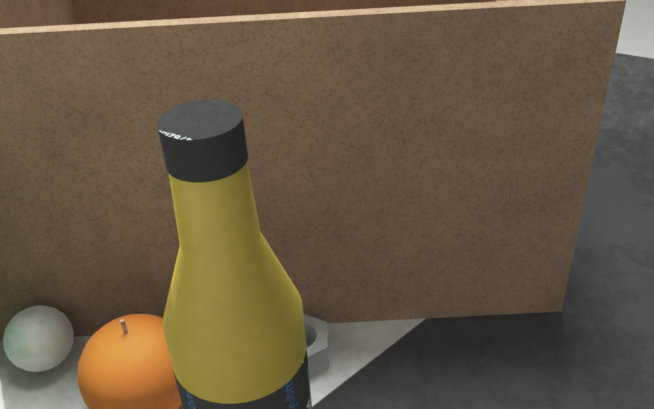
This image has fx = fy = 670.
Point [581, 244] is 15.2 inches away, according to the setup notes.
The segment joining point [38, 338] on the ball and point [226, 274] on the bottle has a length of 6.6 inches.
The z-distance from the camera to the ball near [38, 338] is 12.1 inches.
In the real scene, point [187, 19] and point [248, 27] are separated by 0.9 inches, point to point.
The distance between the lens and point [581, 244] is 15.2 inches.
